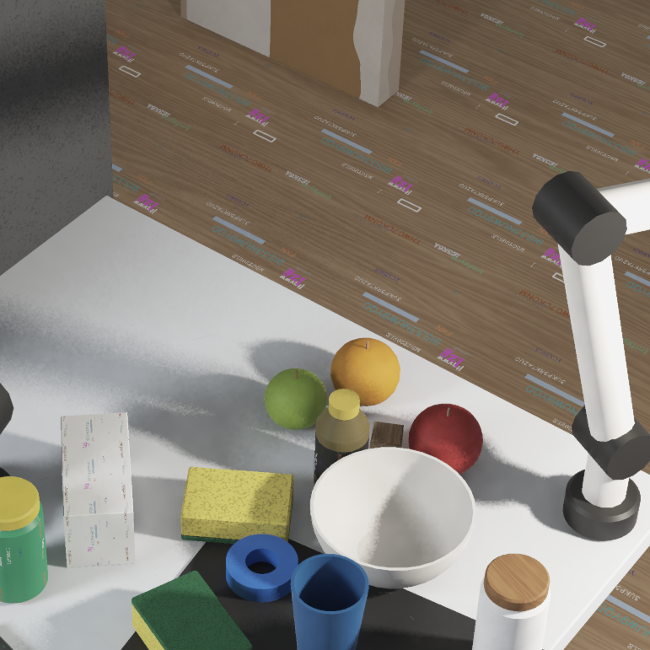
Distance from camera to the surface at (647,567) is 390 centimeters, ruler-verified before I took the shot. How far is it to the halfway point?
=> 195 centimeters
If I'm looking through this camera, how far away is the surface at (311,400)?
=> about 276 centimeters
